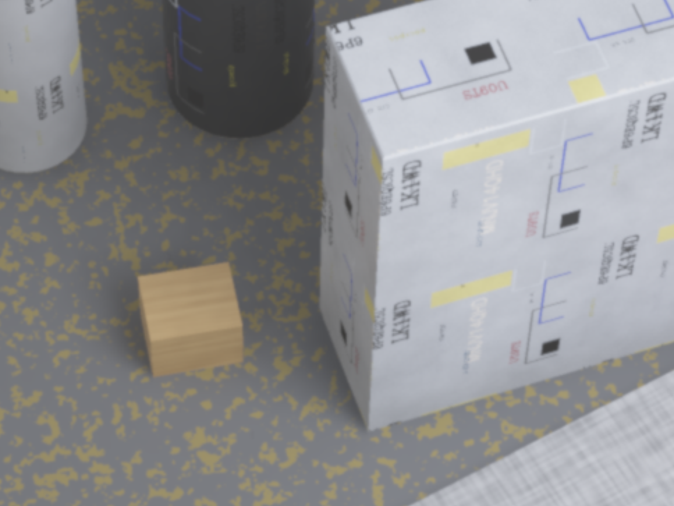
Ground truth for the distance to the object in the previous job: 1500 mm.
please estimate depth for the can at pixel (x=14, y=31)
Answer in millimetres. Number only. 1197
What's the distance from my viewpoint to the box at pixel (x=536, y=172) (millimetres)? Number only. 1094
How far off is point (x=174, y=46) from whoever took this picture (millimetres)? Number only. 1261
